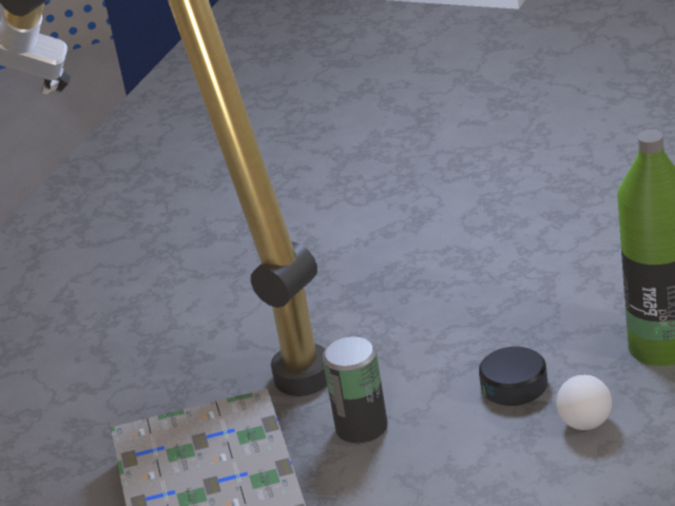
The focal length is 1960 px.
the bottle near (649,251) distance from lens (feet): 7.8
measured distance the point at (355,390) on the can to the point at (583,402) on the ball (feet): 0.9
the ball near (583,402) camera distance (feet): 7.7
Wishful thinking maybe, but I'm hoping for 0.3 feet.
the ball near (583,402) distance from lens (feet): 7.7
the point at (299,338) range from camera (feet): 8.2
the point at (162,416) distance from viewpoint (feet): 8
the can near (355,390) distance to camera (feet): 7.8
